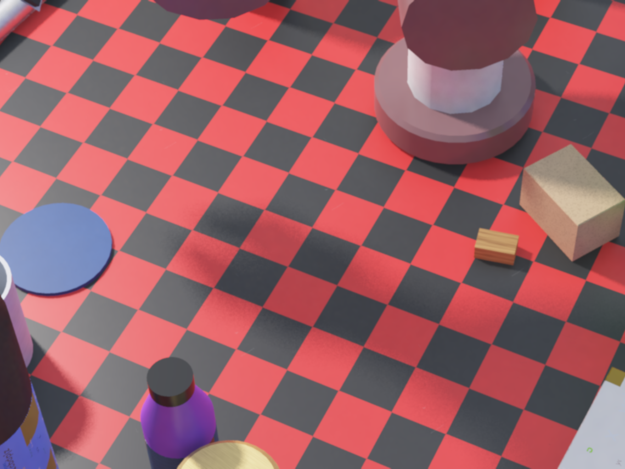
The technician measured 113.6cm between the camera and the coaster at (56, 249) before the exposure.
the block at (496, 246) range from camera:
111.3cm
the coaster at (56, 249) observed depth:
113.6cm
